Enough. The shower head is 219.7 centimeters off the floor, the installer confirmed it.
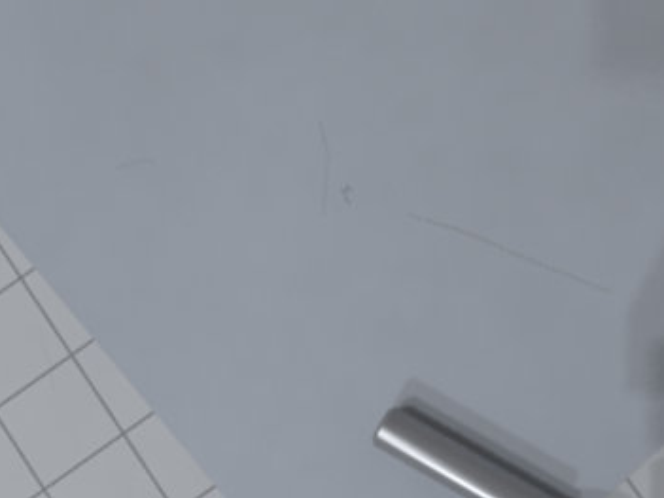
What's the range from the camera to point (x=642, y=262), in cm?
19.6
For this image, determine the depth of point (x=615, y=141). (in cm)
20.2
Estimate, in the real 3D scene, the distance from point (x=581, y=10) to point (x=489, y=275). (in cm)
6.9
